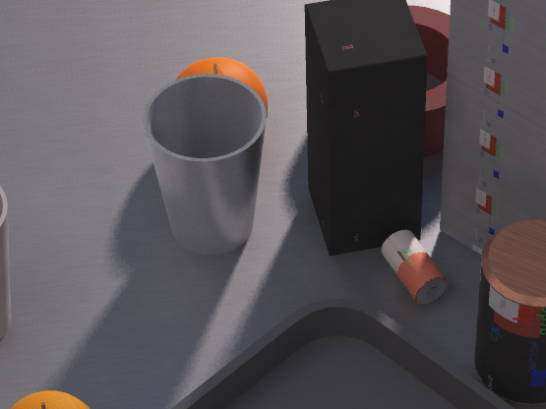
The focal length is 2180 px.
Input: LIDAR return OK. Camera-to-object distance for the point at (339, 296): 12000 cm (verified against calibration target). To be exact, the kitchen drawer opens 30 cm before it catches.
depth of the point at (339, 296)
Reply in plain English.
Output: It looks closer to 152 cm, so I'd double-check that 12000 cm.
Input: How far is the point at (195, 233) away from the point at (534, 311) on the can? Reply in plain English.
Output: Around 27 cm.
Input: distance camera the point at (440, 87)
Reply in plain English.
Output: Around 159 cm.
